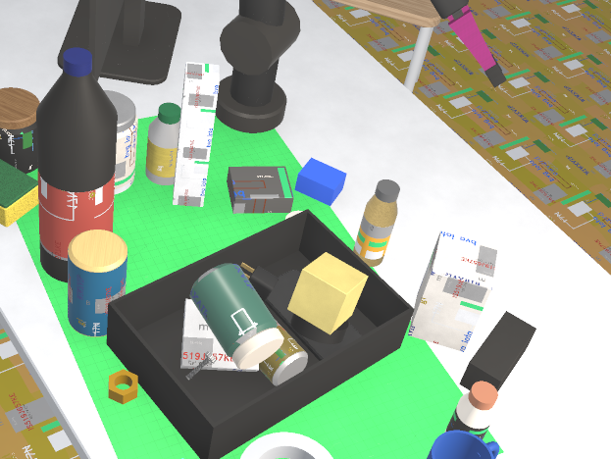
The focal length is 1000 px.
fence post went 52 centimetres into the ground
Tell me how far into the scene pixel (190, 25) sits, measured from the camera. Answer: 167.1 centimetres.
